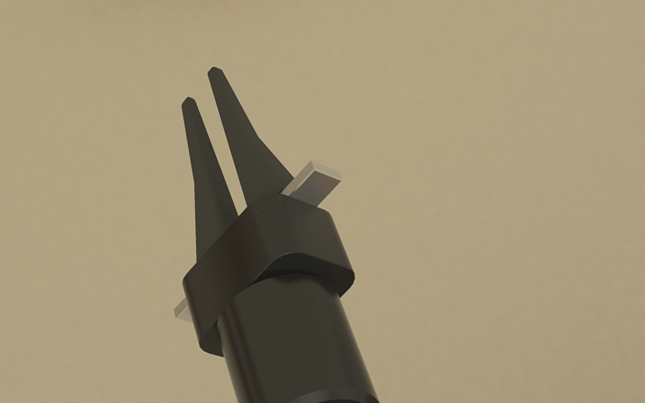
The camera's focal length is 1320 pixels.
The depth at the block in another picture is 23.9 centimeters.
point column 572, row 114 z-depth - 188.6 centimeters
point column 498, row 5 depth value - 198.8 centimeters
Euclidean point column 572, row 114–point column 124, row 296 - 70.4 centimeters
